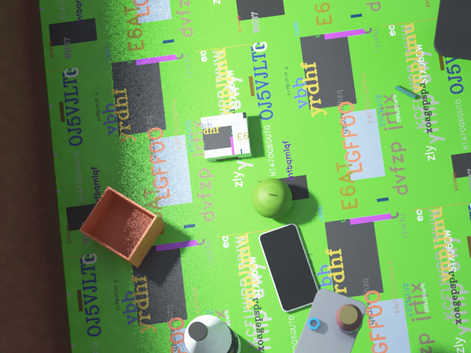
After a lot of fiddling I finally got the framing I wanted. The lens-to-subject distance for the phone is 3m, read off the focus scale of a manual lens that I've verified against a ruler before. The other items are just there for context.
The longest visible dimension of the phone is 0.2m.
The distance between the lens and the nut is 2.8m.
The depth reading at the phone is 3m.
